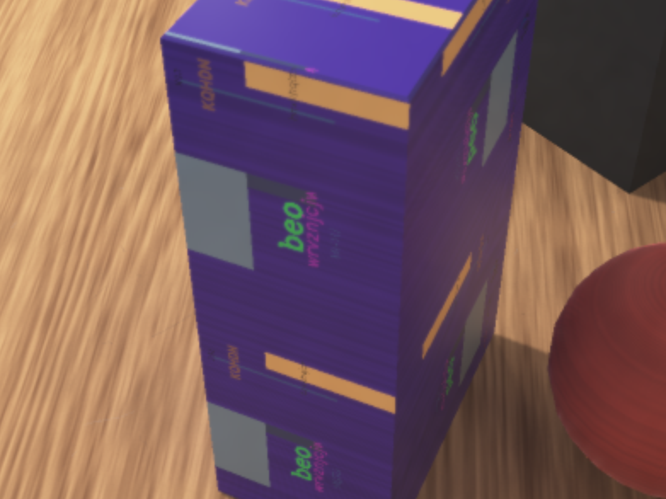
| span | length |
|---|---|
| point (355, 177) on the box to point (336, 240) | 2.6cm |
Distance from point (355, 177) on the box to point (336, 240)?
2.6cm
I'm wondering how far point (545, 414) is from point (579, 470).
~2.9cm
